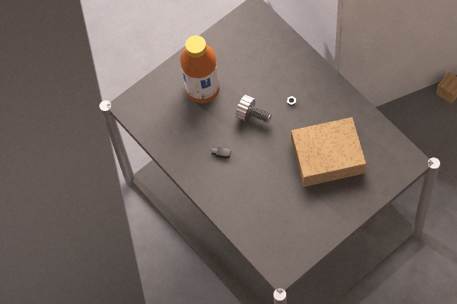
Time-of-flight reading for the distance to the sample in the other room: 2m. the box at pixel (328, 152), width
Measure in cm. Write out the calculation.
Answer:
Depth ≈ 171.7 cm
Edges: (296, 158), (360, 144)
Span in the image = sqrt((360 - 296)^2 + (158 - 144)^2) = 66 px
Focal length ≈ 1150 px
Real span = depth * span in the image / focal length = 171.7 * 66 / 1150 = 9.9 cm
